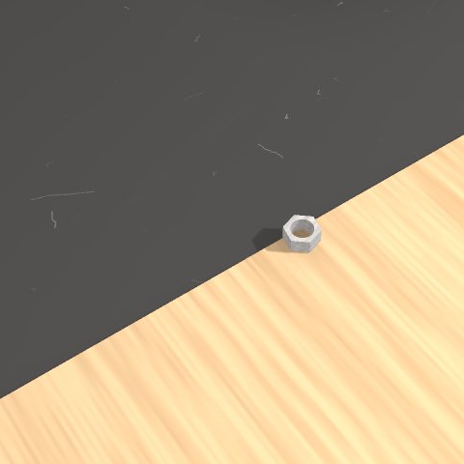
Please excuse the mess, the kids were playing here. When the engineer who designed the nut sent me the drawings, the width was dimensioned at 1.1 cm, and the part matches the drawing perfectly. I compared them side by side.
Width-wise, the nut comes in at 1.1 cm.
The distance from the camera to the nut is 29.4 cm.
